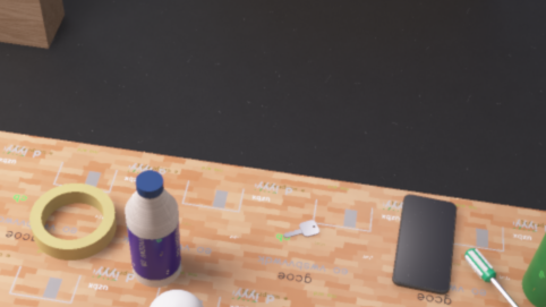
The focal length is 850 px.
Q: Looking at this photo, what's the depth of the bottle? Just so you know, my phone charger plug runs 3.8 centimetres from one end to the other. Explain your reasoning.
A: Real size: about 5.5 cm
Endpoints: (128, 231), (178, 225)
Size in pixels = sqrt((178 - 128)^2 + (231 - 225)^2) = 50 px
Depth = focal length * real size / size in pixels = 850 * 5.5 / 50 = 93.5 cm
